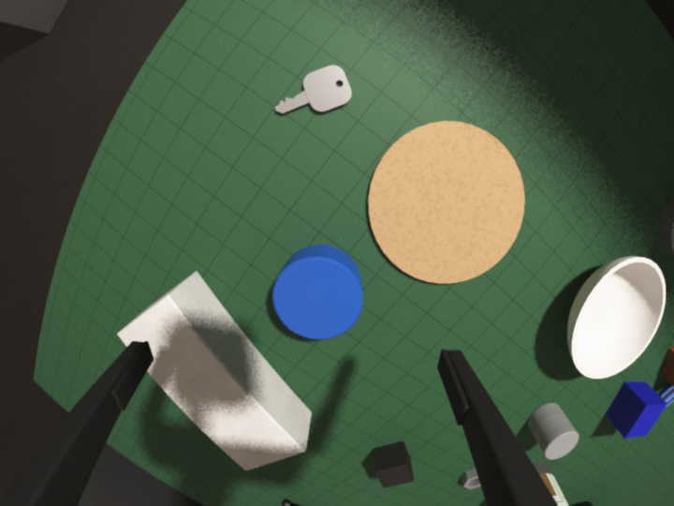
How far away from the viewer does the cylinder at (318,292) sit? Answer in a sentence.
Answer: The distance from the camera to the cylinder at (318,292) is 0.184 m.
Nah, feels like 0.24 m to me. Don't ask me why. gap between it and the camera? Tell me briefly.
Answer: The scene depth at the cylinder at (318,292) is 0.184 m.
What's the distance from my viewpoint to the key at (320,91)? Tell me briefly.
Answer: The scene depth at the key at (320,91) is 0.176 m.
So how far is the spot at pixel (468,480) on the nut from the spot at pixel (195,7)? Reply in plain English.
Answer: Straight-line distance, the spot at pixel (468,480) on the nut to the spot at pixel (195,7): 0.414 m.
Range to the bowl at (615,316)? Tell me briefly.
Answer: The scene depth at the bowl at (615,316) is 0.207 m.
